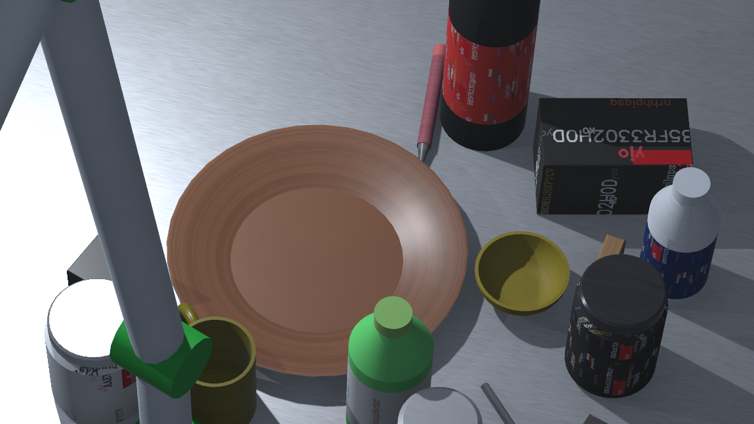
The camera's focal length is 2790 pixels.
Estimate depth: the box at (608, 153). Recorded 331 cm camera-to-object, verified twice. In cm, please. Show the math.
Depth = 331.0 cm (as stated)
No estimate is needed, so the answer is 331.0 cm.
